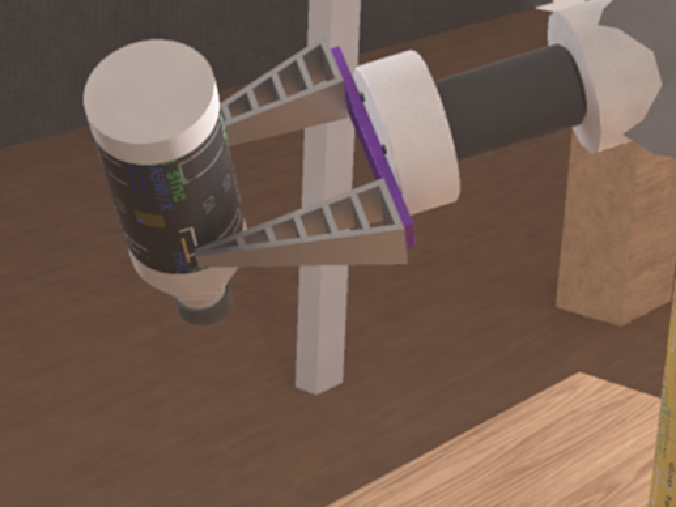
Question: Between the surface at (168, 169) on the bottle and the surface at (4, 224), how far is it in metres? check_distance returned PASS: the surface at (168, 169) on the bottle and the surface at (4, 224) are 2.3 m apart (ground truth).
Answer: 2.3 metres

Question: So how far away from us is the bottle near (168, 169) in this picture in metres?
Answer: 0.635 metres

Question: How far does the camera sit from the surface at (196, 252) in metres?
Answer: 0.671 metres

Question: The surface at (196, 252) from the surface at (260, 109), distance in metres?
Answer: 0.064 metres

